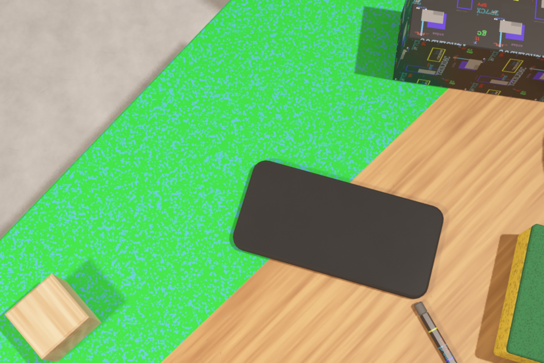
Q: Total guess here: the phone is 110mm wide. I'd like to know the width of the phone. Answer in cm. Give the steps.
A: Depth ≈ 57.8 cm
Opposite edges: (326, 274), (352, 183)
Size in the image = √((352 - 326)² + (274 - 183)²) = 95 px
Focal length ≈ 750 px
Real size = depth · size in the image / focal length = 57.8 · 95 / 750 = 7.3 cm
